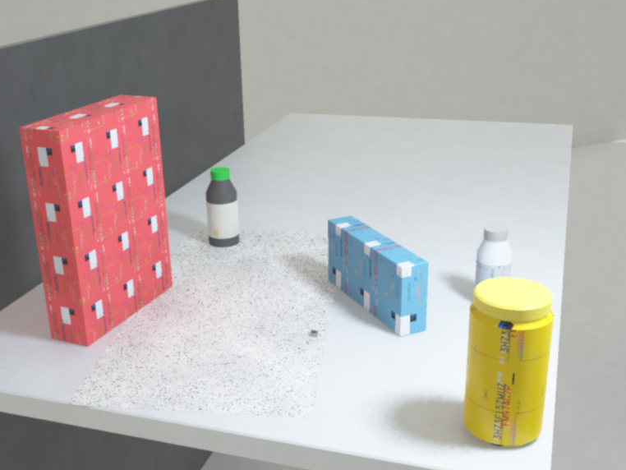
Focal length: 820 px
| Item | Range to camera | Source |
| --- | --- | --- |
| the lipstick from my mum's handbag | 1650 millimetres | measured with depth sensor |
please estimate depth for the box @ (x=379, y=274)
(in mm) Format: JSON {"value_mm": 1023}
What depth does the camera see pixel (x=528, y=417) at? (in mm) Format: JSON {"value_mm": 776}
